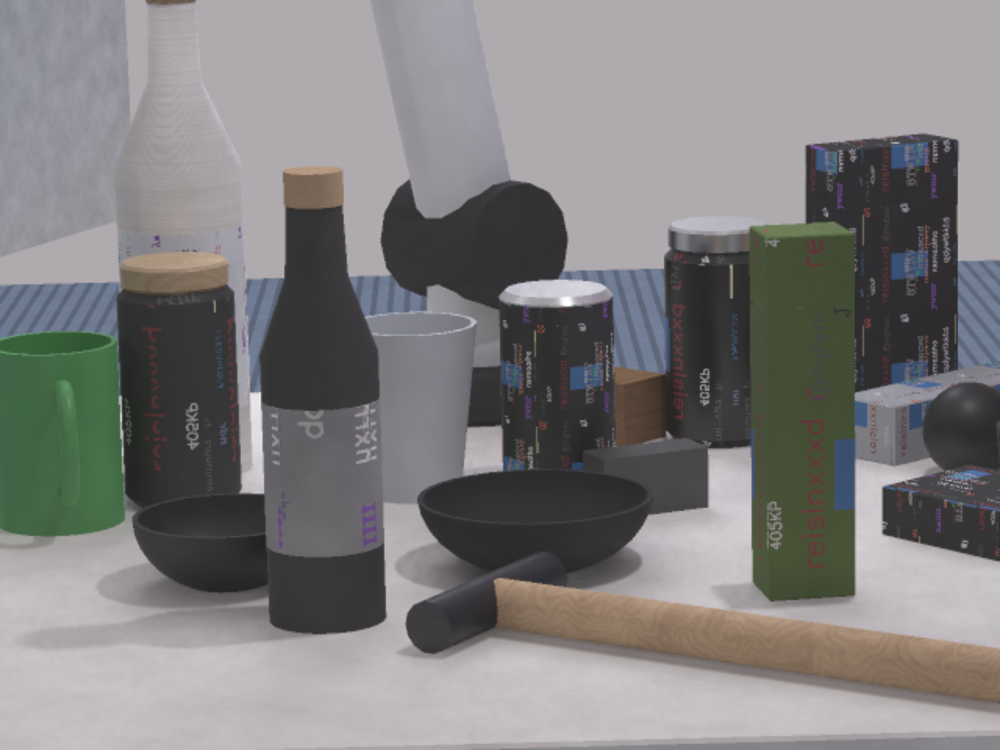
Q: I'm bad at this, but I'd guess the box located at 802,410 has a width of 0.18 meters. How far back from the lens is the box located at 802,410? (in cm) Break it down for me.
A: True size ≈ 5.4 cm
Edge pixels: (750, 412), (853, 411)
Apparent size = √((853 − 750)² + (412 − 411)²) = 103 px
Focal length ≈ 3480 px
Depth = focal length × true size / apparent size = 3480 × 5.4 / 103 = 182.4 cm
